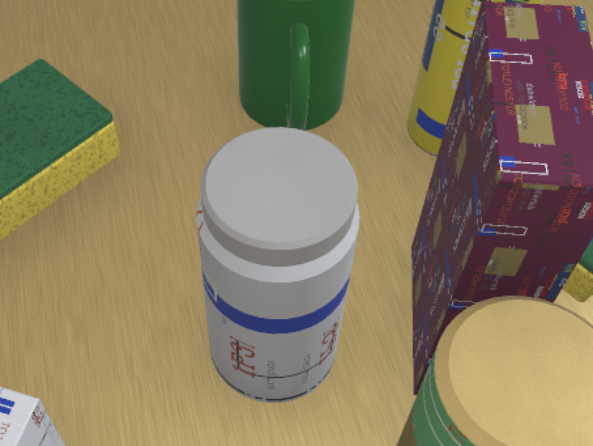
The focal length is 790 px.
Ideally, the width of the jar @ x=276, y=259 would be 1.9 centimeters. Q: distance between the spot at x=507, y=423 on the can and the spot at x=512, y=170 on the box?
8.2 centimeters or so.

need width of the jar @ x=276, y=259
Probably around 6 centimeters.

